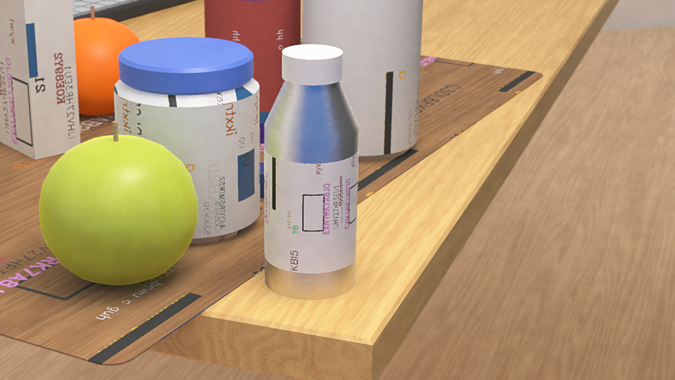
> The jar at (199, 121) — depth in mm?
About 665 mm
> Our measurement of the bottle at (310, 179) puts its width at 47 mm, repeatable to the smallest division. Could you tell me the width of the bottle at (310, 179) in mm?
47 mm
